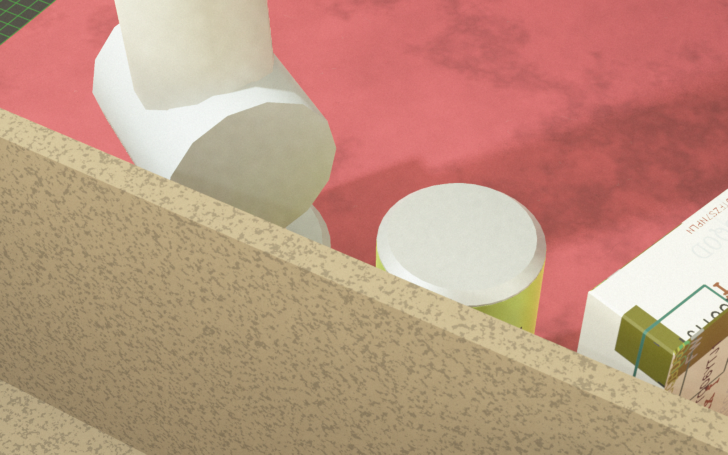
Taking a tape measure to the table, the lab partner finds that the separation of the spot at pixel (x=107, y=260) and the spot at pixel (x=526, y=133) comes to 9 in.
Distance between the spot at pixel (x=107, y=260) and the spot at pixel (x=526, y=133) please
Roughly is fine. You said it's 9 in.
